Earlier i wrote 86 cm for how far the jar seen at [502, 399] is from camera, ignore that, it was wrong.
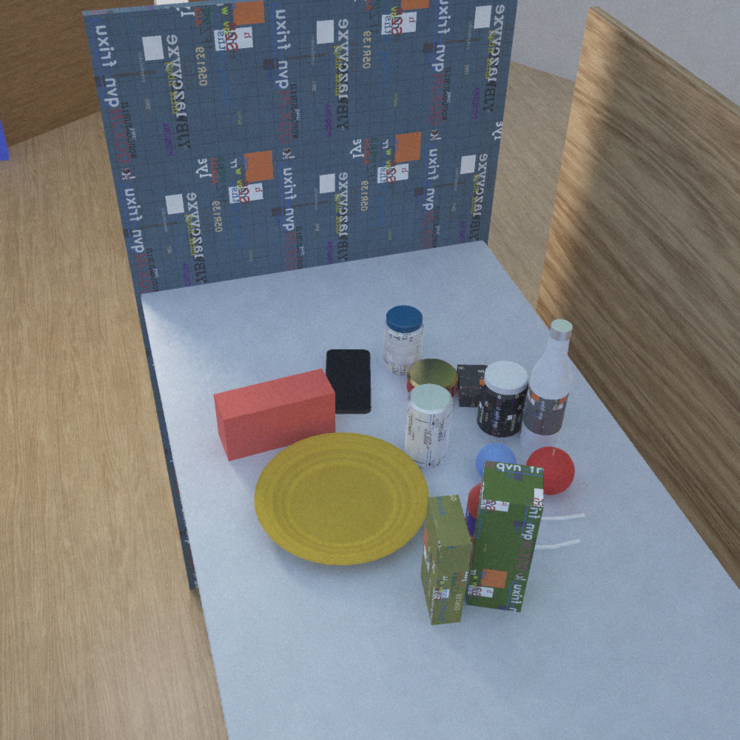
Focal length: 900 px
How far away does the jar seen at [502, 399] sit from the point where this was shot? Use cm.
About 138 cm.

